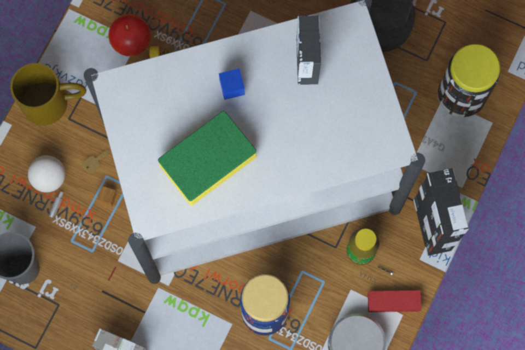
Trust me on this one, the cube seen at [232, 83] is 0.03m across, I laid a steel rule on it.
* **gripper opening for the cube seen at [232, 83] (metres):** 0.03
